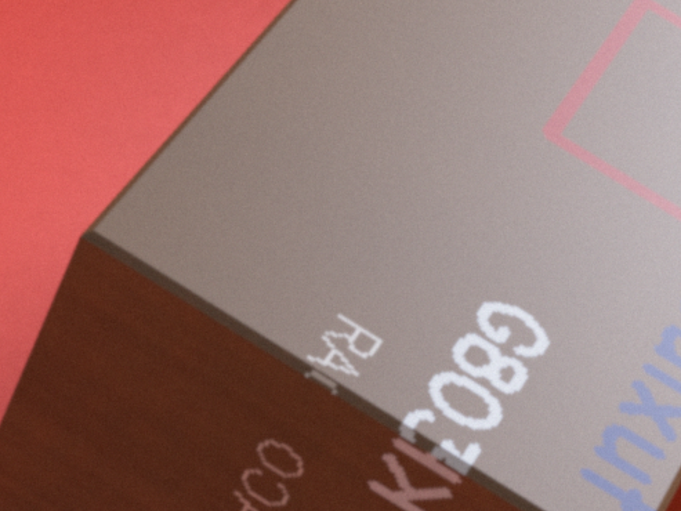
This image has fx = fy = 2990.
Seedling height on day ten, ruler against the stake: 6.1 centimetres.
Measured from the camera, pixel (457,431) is 28 centimetres away.
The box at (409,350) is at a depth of 28 centimetres.
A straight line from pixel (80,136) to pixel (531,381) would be 13 centimetres long.
